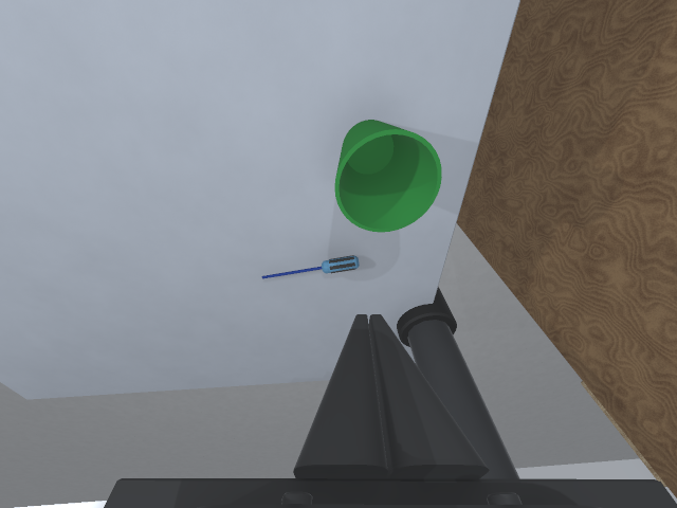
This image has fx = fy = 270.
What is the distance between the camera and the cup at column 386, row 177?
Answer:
26 centimeters.
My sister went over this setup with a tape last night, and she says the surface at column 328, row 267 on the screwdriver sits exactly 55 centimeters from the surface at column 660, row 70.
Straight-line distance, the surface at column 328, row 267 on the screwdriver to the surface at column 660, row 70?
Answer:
55 centimeters.
